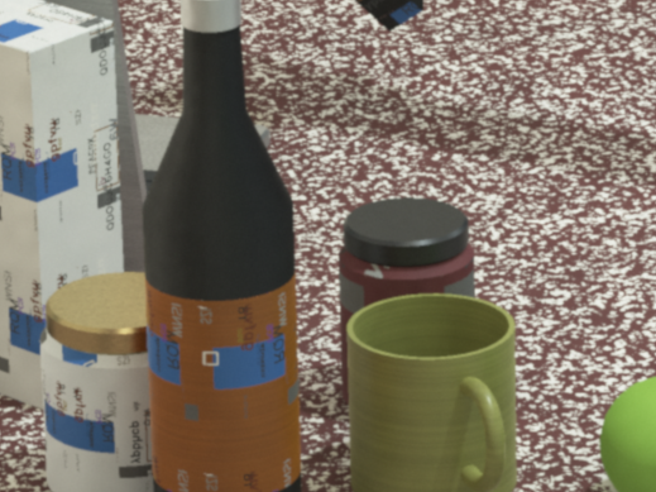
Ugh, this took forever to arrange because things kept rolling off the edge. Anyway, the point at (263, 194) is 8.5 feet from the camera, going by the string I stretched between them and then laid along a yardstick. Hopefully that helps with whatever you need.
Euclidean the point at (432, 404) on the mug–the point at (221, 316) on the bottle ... 0.5 feet.
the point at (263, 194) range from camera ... 8.5 feet.
